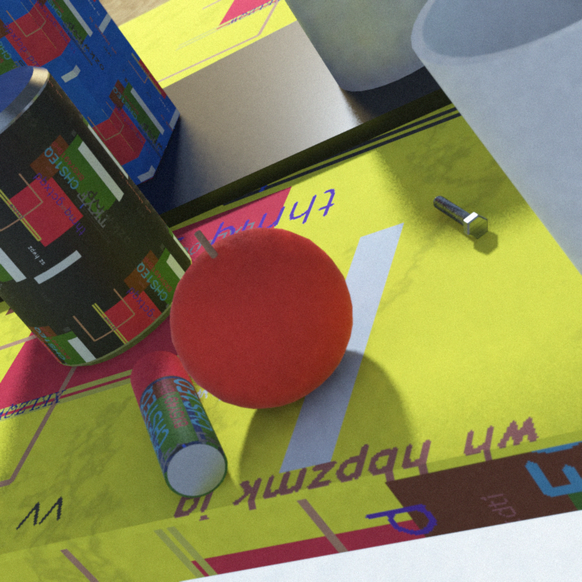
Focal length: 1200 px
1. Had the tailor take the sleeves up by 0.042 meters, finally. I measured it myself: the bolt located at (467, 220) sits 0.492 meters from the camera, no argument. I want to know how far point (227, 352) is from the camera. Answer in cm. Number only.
44.2
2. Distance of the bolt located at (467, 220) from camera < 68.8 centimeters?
Yes
